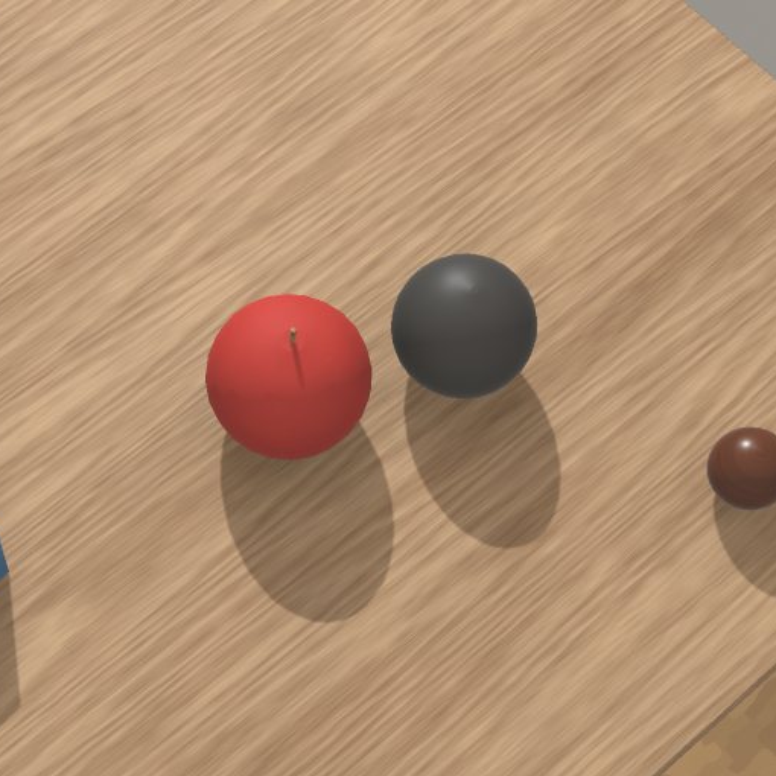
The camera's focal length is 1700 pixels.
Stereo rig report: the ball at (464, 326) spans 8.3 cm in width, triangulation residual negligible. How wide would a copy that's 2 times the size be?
16.6 cm
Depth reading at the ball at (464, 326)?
96.6 cm
